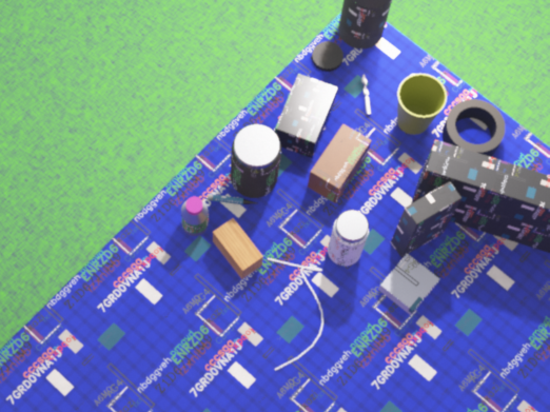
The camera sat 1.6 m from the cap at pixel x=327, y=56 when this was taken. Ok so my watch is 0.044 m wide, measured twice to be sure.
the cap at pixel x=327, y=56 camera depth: 1.6 m
